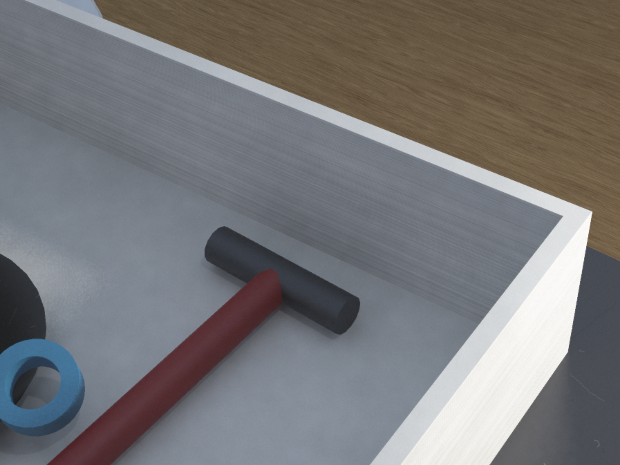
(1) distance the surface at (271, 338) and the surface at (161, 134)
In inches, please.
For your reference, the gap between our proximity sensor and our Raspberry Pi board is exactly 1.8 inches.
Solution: 7.1 inches
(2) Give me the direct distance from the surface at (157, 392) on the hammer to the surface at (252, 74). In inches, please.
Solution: 73.9 inches
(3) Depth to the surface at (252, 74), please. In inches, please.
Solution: 98 inches
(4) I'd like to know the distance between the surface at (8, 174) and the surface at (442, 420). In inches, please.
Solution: 17.6 inches
